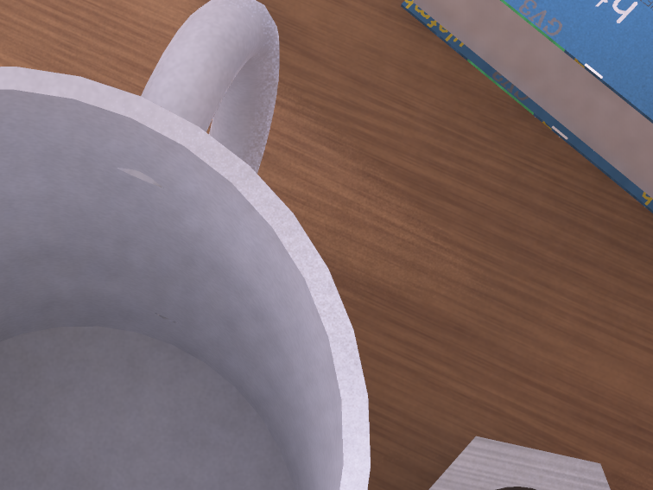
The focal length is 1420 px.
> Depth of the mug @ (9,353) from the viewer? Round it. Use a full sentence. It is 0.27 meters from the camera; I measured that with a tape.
The z-distance from the camera to the mug @ (9,353) is 0.27 meters.
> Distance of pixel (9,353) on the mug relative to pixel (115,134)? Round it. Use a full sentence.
The distance from pixel (9,353) on the mug to pixel (115,134) is 0.11 meters.
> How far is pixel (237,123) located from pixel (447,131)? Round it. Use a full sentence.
As the crow flies, pixel (237,123) to pixel (447,131) is 0.07 meters.
